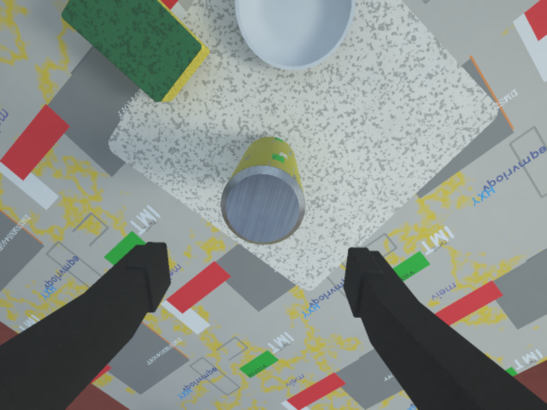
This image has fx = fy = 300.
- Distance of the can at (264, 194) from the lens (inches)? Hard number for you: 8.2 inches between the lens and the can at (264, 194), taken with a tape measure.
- 8.2 inches
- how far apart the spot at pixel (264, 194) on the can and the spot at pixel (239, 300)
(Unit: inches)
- roughly 10.8 inches
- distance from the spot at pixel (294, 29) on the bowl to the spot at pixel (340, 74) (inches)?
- roughly 2.7 inches
